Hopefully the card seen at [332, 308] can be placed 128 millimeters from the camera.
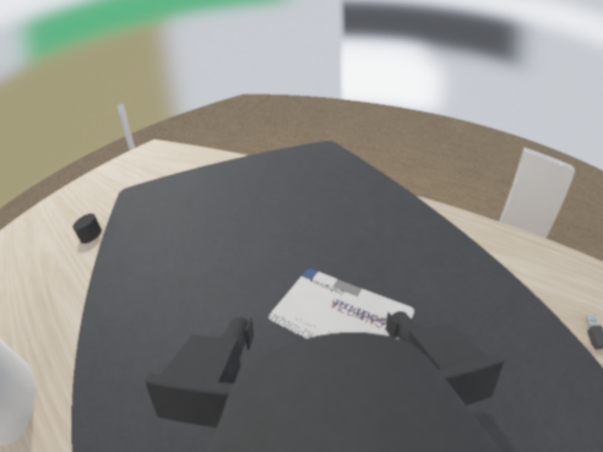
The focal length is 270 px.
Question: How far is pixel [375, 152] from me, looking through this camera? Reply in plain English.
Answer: Pixel [375, 152] is at a depth of 2329 millimeters.

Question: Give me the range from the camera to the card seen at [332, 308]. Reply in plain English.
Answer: In camera coordinates, the card seen at [332, 308] has a depth of 177 millimeters.

